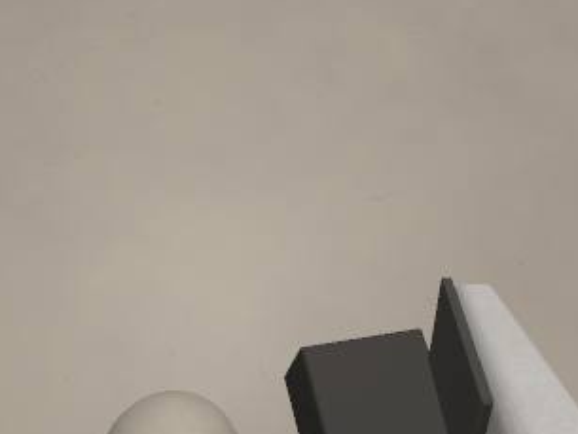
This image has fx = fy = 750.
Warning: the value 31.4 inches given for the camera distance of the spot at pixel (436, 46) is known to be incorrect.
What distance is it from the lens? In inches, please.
15
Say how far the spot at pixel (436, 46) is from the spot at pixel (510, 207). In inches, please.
3.8
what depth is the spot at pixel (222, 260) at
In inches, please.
11.4
